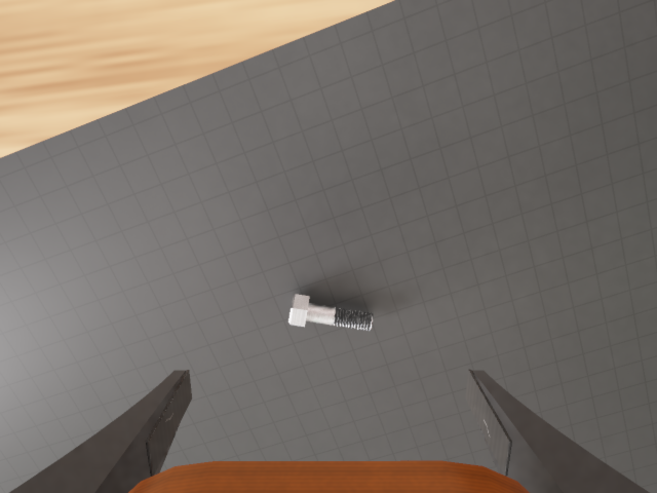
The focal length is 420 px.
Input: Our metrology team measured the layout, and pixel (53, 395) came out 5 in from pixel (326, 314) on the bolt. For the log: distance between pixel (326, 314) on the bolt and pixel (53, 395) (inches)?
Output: Straight line: 5 in.
